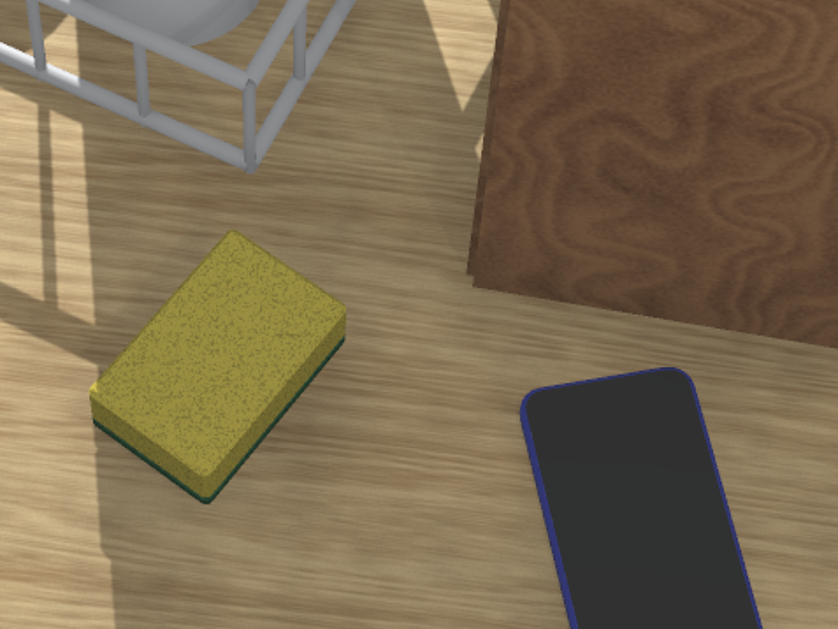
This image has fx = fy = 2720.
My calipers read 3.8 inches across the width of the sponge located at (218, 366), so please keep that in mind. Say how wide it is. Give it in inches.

3.8 inches

